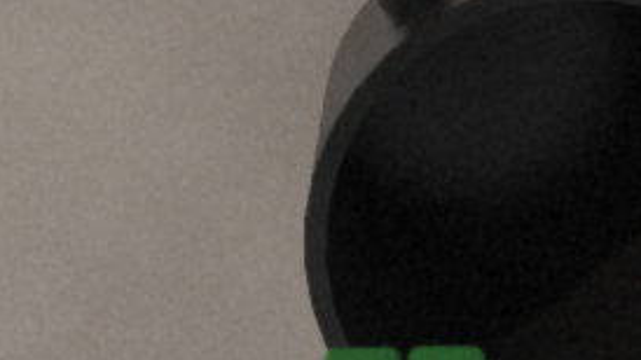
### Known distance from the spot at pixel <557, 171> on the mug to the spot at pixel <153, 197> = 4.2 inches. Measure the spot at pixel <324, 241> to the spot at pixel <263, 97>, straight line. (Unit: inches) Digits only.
4.5

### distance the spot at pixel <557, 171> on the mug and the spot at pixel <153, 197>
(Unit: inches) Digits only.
4.2

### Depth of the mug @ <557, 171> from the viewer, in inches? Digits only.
13.2

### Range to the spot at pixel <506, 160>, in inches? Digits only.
13.2

